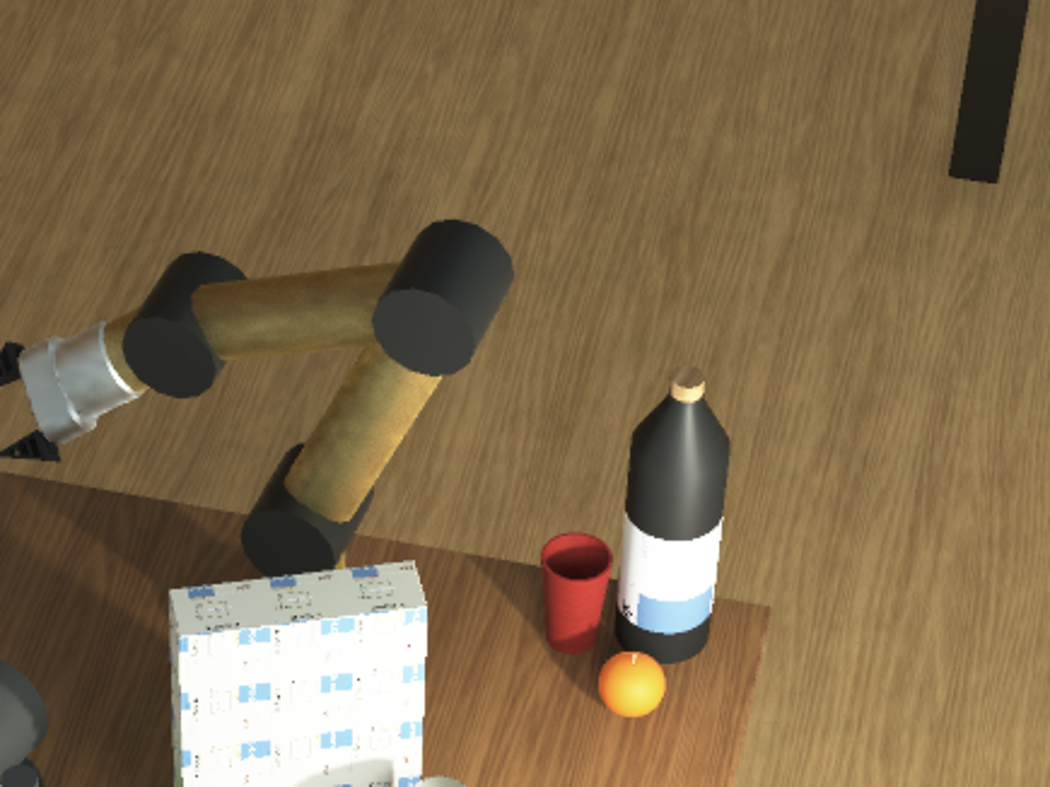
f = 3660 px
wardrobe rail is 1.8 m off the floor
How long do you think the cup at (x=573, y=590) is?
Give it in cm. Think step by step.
Depth ≈ 335.6 cm
Endpoints: (576, 534), (576, 653)
Apparent span = 653 - 534 = 119 px
Real span = depth * apparent span / focal length = 335.6 * 119 / 3660 = 10.9 cm
